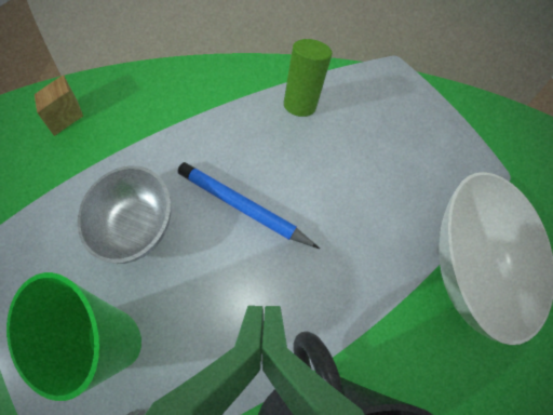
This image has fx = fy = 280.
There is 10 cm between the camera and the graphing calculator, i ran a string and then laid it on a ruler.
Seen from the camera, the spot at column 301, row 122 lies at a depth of 28.9 cm.
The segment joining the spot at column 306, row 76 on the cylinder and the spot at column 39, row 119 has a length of 34.9 cm.
